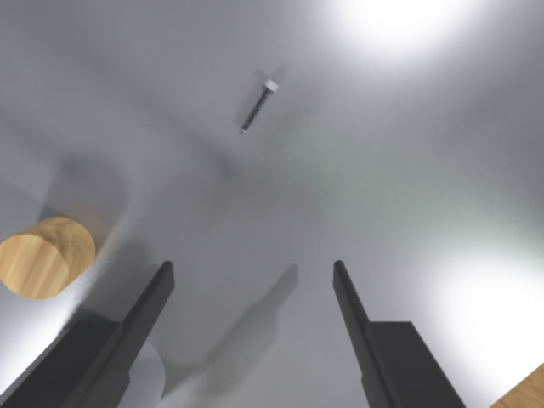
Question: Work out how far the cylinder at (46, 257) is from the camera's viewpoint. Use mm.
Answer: 189

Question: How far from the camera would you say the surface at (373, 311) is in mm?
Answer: 231

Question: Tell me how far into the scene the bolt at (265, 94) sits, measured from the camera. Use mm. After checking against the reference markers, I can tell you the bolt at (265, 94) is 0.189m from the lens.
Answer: 189

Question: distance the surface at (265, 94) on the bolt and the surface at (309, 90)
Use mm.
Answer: 26

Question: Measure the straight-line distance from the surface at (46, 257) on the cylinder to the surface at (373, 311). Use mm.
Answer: 205

